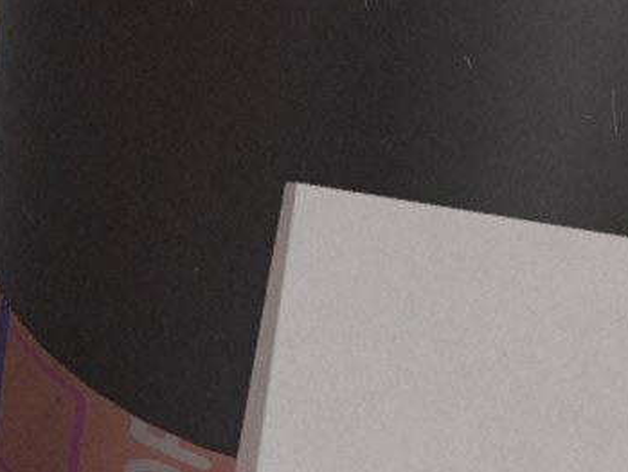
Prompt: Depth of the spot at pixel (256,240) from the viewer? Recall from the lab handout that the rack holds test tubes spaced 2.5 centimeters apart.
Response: About 35.8 centimeters from the camera.

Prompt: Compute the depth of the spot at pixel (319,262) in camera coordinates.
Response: The spot at pixel (319,262) sits about 23.7 centimeters away.

